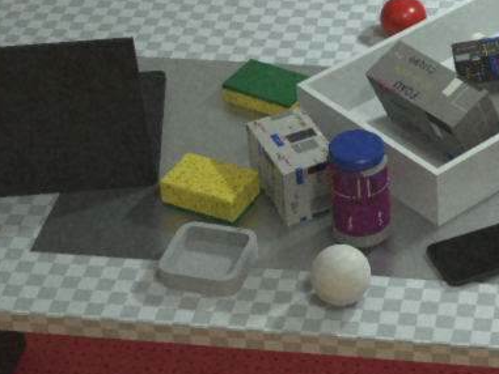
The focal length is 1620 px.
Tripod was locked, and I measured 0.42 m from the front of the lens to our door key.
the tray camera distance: 1.86 m.
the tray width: 0.1 m.
